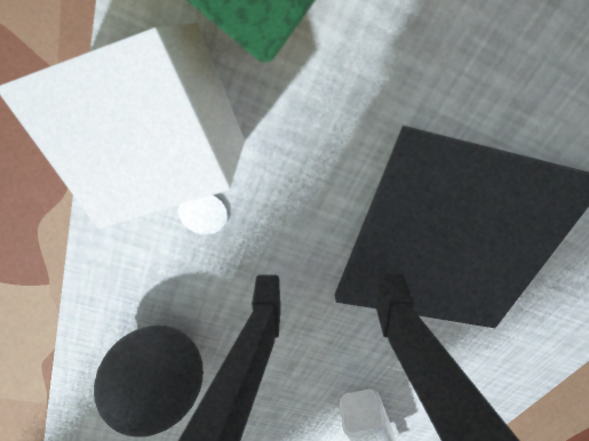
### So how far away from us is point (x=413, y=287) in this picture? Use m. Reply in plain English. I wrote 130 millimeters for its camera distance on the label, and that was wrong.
0.148 m.

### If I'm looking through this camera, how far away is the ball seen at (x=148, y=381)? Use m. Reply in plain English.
It's roughly 0.131 m from the lens.

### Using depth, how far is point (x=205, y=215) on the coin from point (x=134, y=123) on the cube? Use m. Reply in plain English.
About 0.057 m.

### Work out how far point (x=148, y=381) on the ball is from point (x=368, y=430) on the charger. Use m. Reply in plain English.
0.111 m or so.

